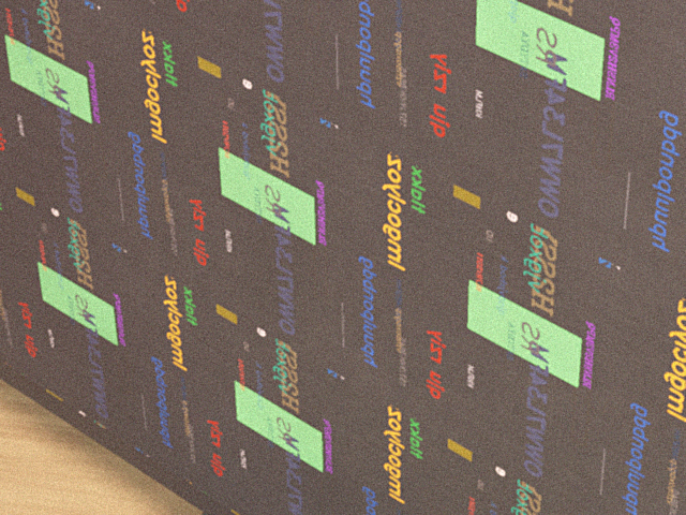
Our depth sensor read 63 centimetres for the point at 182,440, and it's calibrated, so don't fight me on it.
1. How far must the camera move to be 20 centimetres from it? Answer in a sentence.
That comes to 43 centimetres.
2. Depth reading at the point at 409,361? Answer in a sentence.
The depth is 53 centimetres.
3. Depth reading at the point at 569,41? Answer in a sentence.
The depth is 43.4 centimetres.
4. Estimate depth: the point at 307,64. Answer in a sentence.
The camera is 49.7 centimetres from the point at 307,64.
